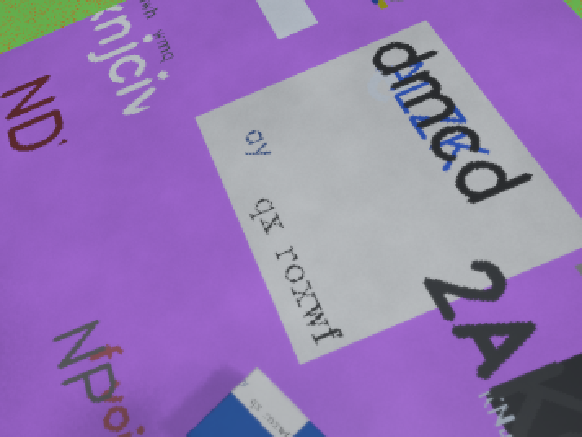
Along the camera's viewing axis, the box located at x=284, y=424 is 19.6 cm out.
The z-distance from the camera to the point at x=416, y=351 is 22.9 cm.
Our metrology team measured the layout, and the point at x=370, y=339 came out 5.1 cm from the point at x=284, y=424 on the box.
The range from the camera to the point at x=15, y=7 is 36 cm.
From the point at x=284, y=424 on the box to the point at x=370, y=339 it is 5.1 cm.
